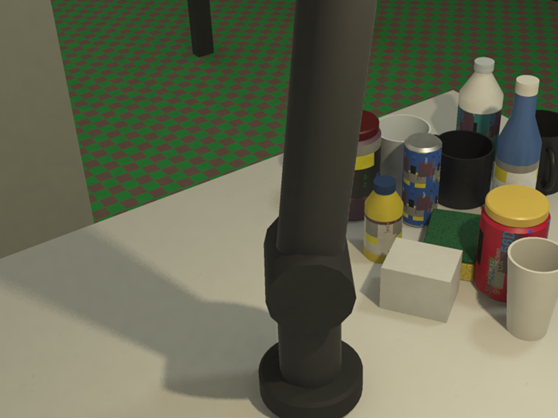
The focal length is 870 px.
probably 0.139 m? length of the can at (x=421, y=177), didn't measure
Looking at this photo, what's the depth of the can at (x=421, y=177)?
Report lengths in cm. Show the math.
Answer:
Real size ≈ 13.9 cm
Endpoints: (418, 226), (423, 132)
Size in pixels = √((423 − 418)² + (226 − 132)²) = 94 px
Distance = focal length × real size / size in pixels = 870 × 13.9 / 94 = 128.6 cm
